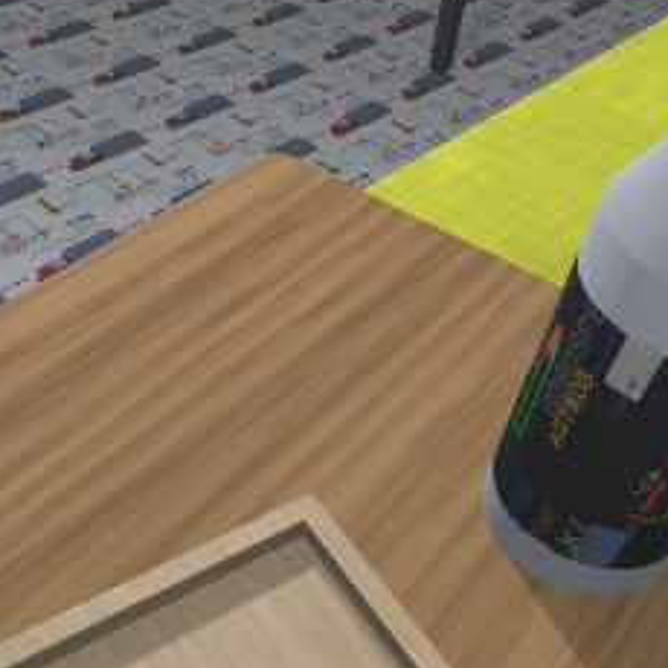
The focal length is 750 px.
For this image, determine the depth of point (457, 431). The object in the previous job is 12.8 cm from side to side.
27.7 cm

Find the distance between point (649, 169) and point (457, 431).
12.4 cm

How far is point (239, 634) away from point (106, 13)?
265.1 cm

